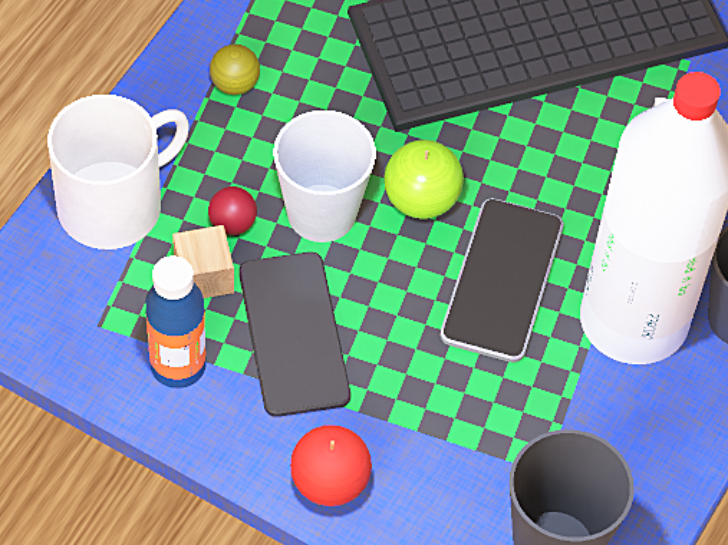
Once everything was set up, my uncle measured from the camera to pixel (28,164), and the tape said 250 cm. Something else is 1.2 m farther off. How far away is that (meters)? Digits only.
3.7

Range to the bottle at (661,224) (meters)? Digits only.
1.48

